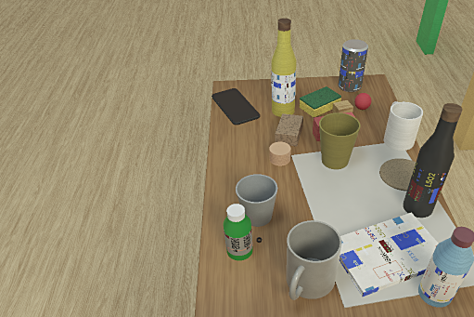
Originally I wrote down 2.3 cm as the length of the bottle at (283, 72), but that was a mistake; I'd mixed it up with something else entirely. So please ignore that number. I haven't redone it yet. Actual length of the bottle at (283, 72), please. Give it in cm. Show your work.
Distance from the camera ≈ 99.7 cm
Edge pixels: (284, 18), (284, 112)
Span in pixels = 112 - 18 = 94 px
Focal length ≈ 420 px
Physical span = distance from the camera × span in pixels / focal length = 99.7 × 94 / 420 = 22.3 cm
